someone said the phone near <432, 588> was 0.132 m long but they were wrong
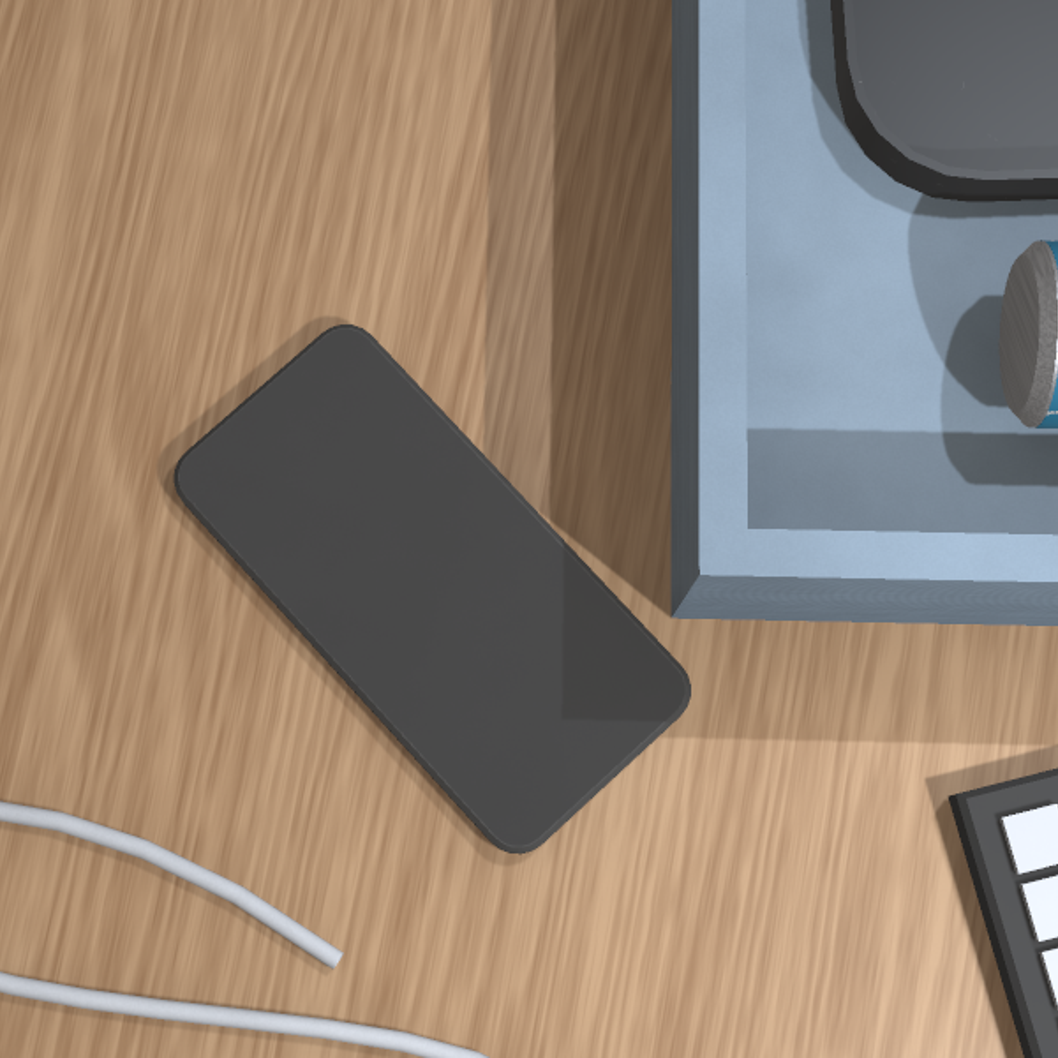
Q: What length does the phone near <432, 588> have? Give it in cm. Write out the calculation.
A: Distance ≈ 63.2 cm
Edge pixels: (253, 394), (610, 780)
Size in the image = √((610 − 253)² + (780 − 394)²) = 526 px
Focal length ≈ 2190 px
Actual size = distance × size in the image ÷ focal length = 63.2 × 526 ÷ 2190 = 15.2 cm
